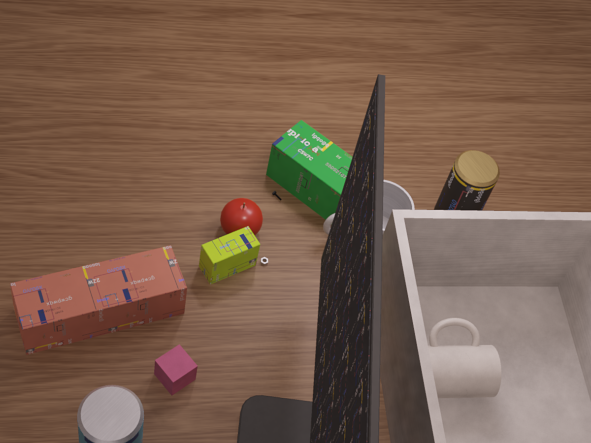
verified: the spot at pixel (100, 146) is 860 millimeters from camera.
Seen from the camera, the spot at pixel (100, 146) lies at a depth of 860 millimeters.
